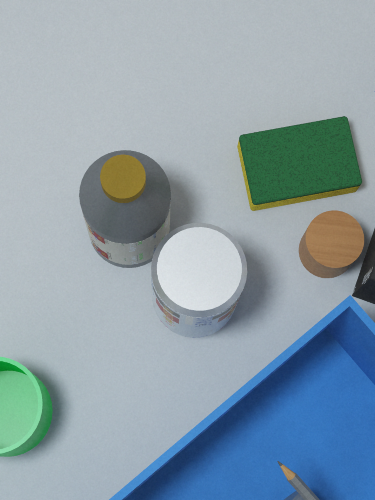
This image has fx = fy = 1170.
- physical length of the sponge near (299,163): 90 mm
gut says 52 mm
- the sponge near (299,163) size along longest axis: 90 mm
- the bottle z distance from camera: 789 mm
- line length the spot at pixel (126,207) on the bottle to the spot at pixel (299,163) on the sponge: 183 mm
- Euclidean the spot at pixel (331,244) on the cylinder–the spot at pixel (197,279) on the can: 134 mm
